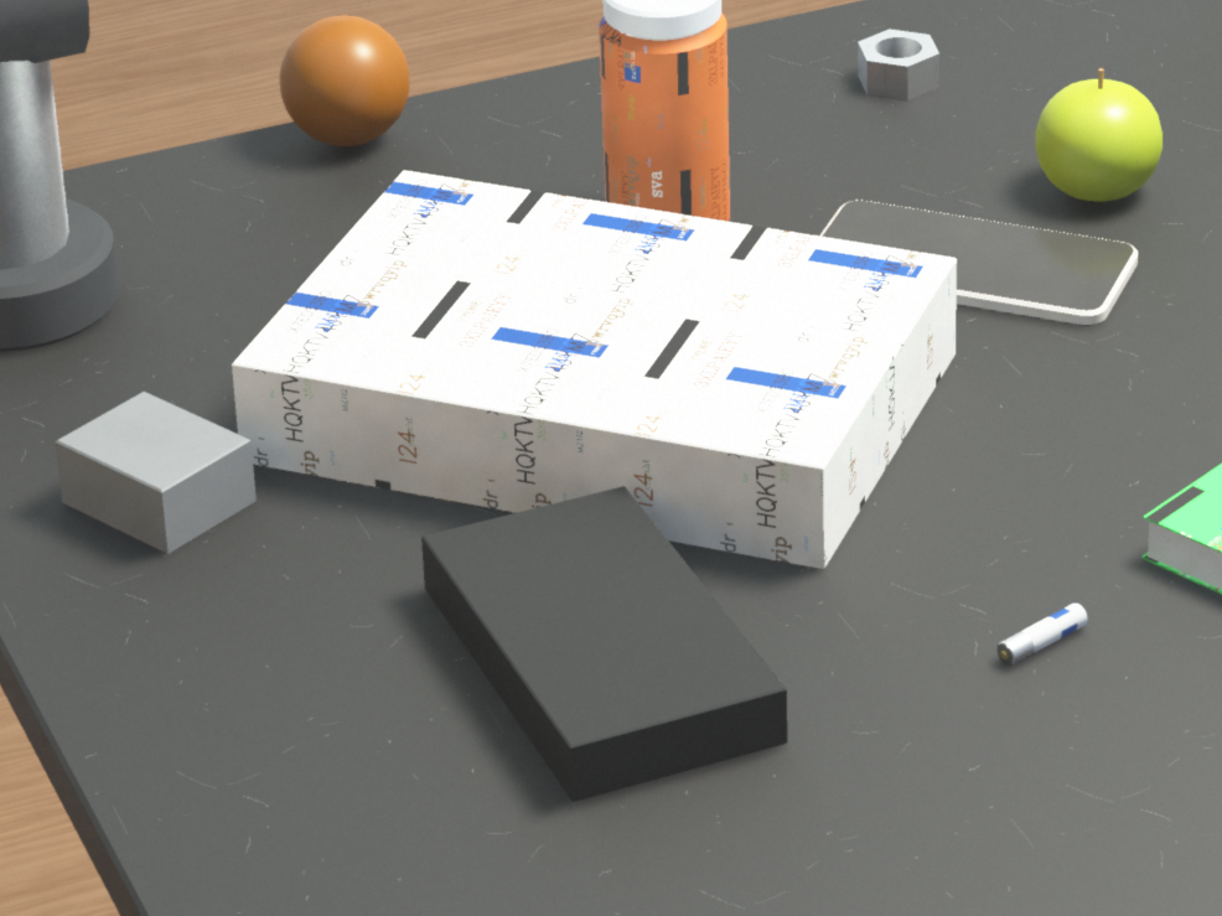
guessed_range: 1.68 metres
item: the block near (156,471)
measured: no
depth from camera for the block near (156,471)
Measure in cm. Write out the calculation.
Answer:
Physical size: about 8.3 cm
Opposite edges: (69, 433), (238, 510)
Size in pixels = sqrt((238 - 69)^2 + (510 - 433)^2) = 186 px
Focal length: about 4260 px
Distance from the camera = focal length * physical size / size in pixels = 4260 * 8.3 / 186 = 190.1 cm
